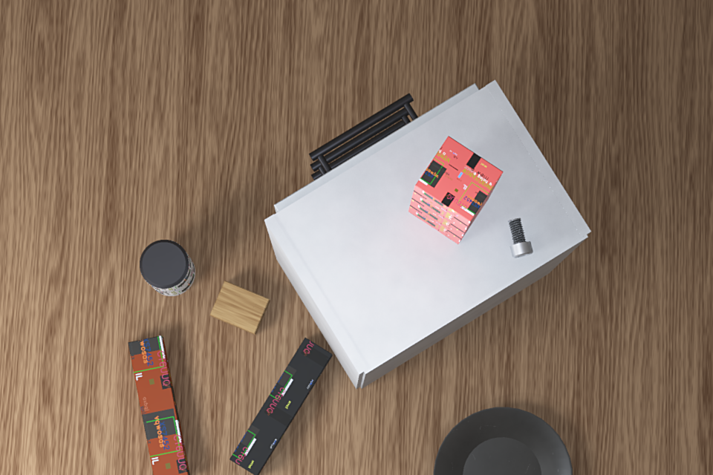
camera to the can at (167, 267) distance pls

8.5 feet

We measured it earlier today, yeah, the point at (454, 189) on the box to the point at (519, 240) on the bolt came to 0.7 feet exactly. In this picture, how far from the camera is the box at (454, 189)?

6.7 feet

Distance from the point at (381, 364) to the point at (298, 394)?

1.3 feet

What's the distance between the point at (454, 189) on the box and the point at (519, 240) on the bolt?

0.7 feet

